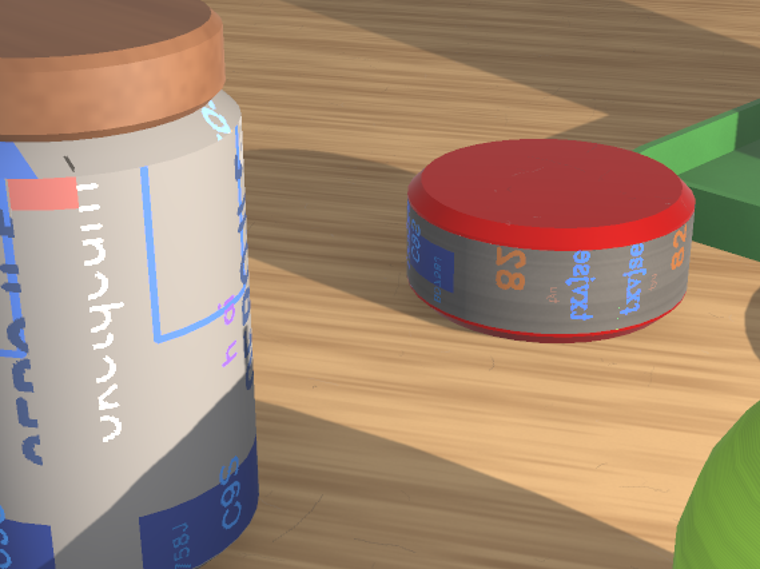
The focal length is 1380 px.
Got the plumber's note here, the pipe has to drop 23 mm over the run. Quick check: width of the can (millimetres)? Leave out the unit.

81

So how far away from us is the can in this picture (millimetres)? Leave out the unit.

373

